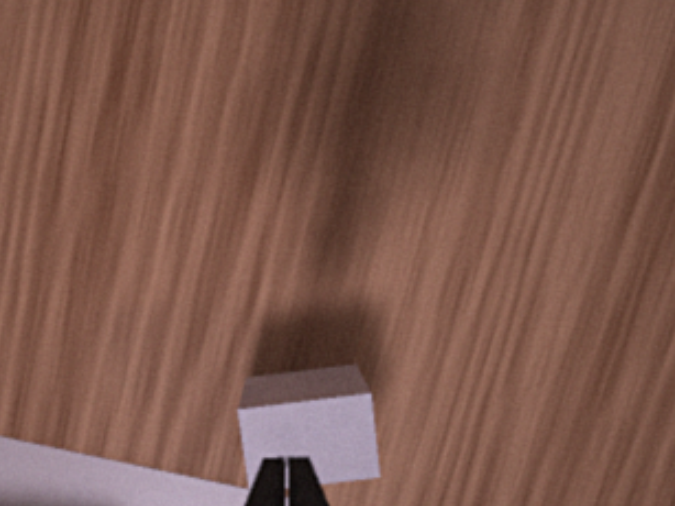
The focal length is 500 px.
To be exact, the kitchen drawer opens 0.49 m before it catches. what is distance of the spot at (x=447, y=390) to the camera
About 0.241 m
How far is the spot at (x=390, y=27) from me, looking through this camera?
About 0.229 m
